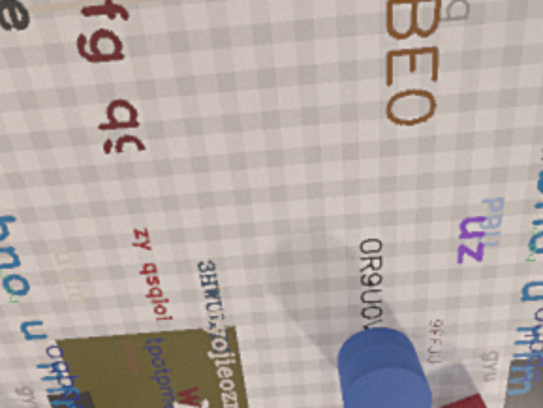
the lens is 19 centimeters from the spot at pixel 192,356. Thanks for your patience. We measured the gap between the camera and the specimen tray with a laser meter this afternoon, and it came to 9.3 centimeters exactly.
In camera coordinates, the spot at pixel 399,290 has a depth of 17.7 centimeters.
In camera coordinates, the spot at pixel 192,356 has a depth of 19 centimeters.
